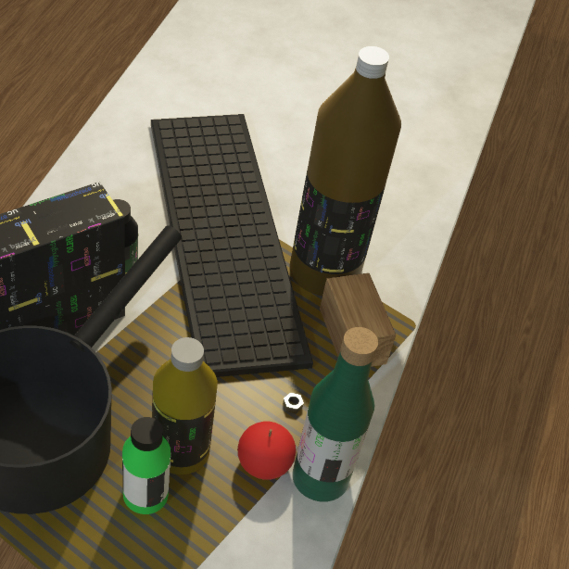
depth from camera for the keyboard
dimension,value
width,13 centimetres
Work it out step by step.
Actual size ≈ 13.0 cm (as stated)
Endpoints: (176, 259), (276, 231)
Size in pixels = √((276 - 176)² + (259 - 231)²) = 104 px
Focal length ≈ 1000 px
Distance from the camera = focal length · actual size / size in pixels = 1000 · 13.0 / 104 = 125.0 cm
